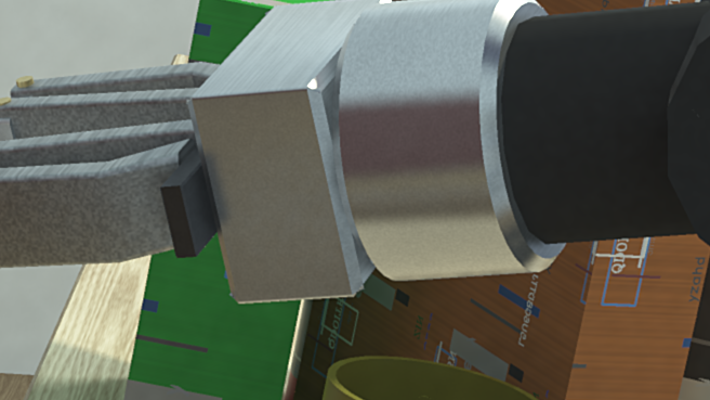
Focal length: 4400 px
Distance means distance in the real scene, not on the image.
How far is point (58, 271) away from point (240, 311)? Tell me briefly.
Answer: 333.6 centimetres or so.
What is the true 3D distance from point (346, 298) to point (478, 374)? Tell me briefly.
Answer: My estimate is 13.6 centimetres.
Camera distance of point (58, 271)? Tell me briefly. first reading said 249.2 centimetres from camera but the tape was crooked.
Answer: 502.7 centimetres, roughly.
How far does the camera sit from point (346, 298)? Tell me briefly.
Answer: Estimated at 177.9 centimetres.
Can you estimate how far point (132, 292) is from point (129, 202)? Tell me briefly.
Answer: They're about 94.5 centimetres apart.
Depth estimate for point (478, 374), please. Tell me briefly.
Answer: Depth: 165.5 centimetres.
